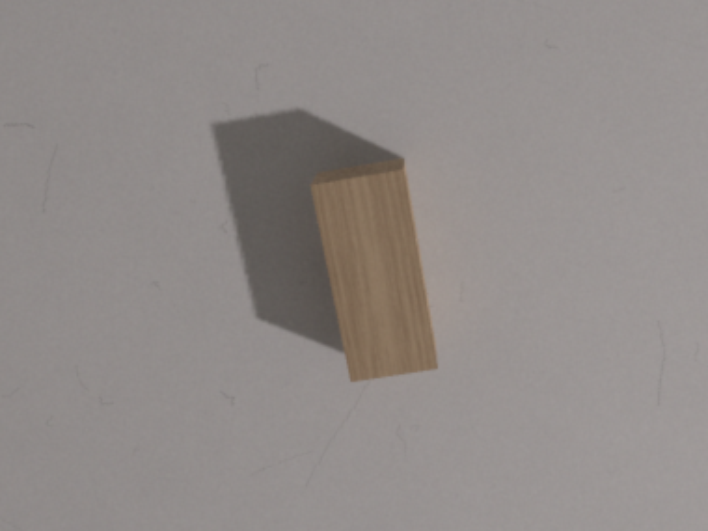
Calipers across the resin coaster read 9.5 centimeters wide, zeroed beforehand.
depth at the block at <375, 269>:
31.3 centimeters
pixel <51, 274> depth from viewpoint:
34.7 centimeters
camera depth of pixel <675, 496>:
35.8 centimeters
